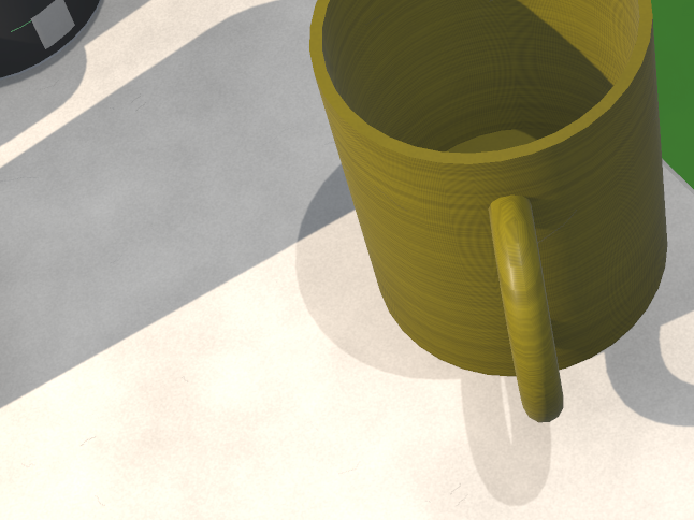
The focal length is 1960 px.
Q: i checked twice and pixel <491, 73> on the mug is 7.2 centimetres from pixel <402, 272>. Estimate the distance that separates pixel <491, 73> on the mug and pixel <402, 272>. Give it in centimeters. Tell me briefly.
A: It comes to 7.2 centimeters.
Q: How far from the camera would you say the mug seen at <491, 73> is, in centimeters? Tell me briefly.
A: It's 53.6 centimeters away.
